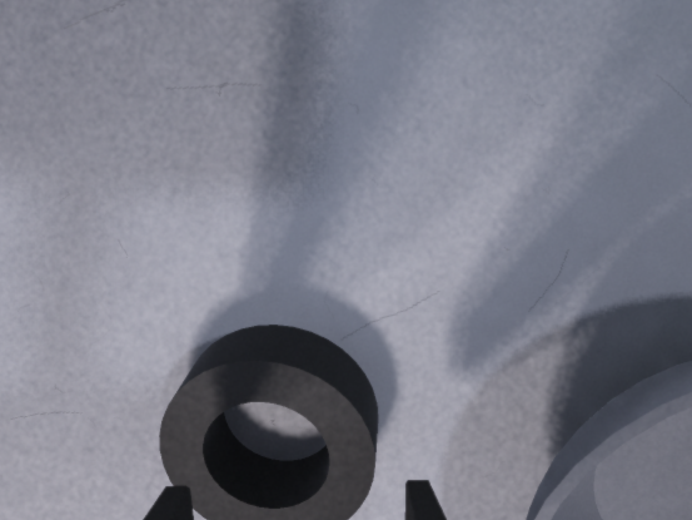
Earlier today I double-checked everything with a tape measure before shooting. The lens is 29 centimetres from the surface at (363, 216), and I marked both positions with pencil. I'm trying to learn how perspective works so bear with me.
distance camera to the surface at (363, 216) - 29 centimetres.
